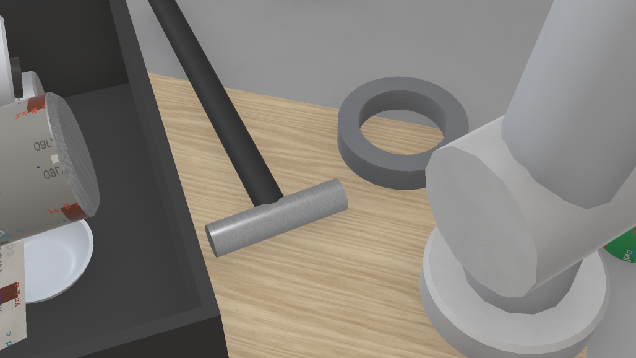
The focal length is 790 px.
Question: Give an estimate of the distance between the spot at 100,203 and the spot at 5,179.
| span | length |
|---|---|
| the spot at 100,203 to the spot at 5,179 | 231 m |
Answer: I think there's been a mix-up: it looks like 231 mm, not 231 m.

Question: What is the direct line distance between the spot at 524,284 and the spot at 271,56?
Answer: 389 mm

